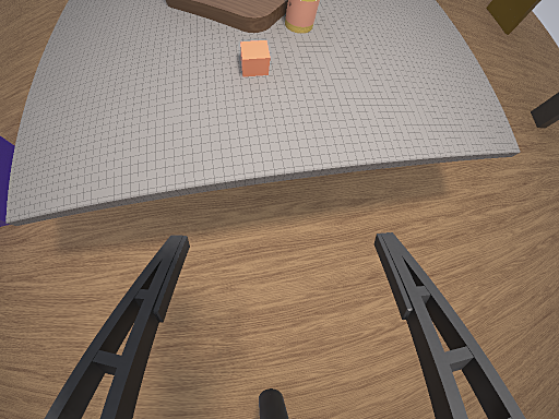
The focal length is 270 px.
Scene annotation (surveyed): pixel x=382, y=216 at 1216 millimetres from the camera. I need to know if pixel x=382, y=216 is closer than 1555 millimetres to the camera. Yes
